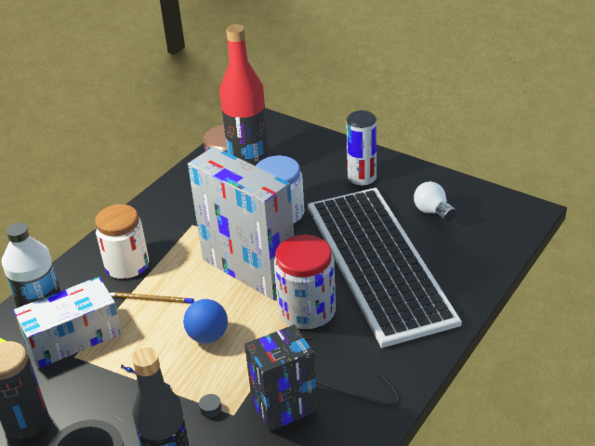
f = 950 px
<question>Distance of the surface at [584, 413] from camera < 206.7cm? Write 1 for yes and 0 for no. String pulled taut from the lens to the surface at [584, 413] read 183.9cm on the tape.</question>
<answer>1</answer>
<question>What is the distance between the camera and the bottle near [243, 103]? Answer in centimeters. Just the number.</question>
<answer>135.6</answer>
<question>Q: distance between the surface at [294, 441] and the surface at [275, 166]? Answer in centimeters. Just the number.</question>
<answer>42.7</answer>
